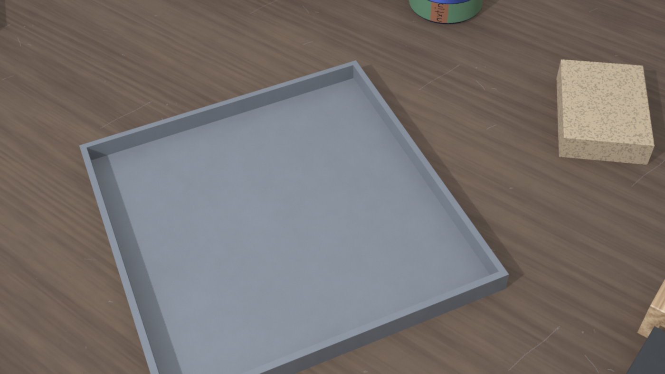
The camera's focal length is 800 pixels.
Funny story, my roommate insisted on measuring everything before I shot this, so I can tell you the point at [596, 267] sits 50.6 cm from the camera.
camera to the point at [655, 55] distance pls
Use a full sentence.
The camera sees the point at [655, 55] at a depth of 63.9 cm.
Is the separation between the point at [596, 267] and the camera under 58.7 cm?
Yes.
